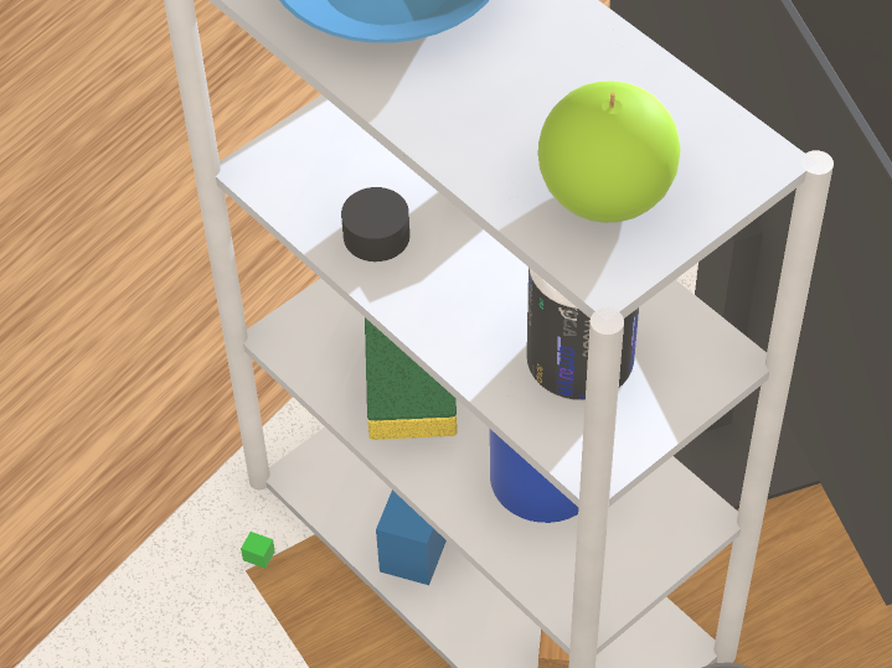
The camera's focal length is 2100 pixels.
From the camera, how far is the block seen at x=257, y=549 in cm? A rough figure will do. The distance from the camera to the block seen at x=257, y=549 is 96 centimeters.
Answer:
96
